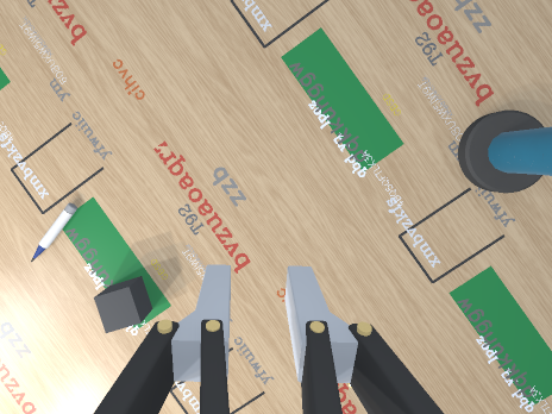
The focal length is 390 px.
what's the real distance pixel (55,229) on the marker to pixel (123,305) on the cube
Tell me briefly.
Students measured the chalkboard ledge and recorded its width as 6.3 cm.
Estimated: 12.7 cm.
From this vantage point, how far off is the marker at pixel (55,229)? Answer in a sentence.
Its depth is about 45.5 cm.
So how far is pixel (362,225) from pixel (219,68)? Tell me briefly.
About 24.8 cm apart.
